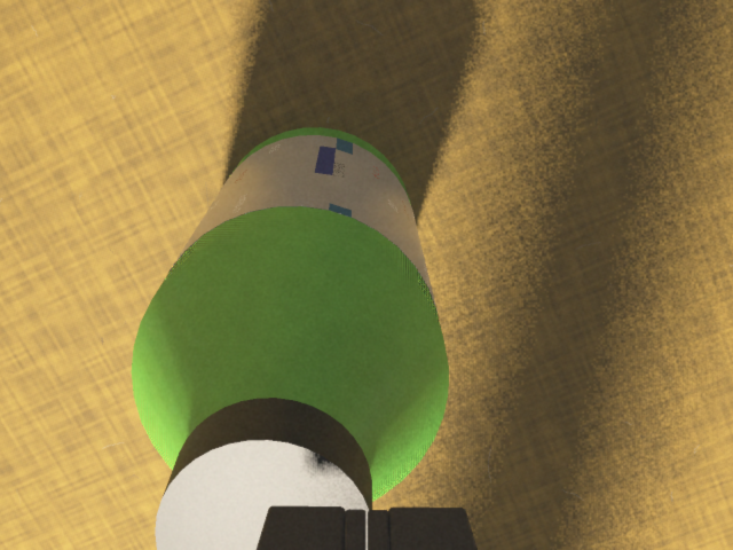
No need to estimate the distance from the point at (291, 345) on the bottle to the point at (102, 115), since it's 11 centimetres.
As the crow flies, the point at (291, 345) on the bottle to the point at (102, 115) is 11 centimetres.
